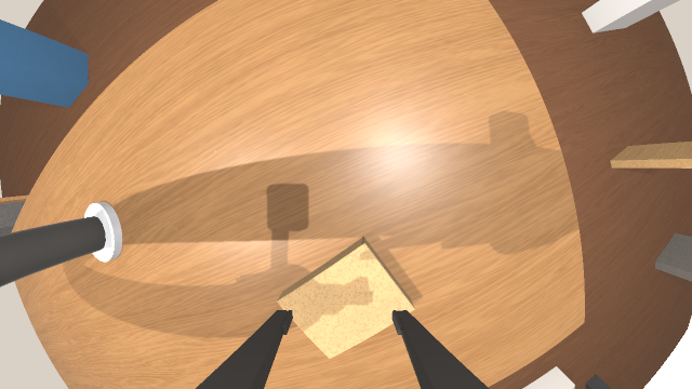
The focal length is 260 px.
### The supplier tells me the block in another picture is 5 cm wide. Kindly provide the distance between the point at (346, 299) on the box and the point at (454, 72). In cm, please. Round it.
27

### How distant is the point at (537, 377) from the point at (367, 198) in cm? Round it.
212

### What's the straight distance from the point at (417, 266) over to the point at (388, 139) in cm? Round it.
14

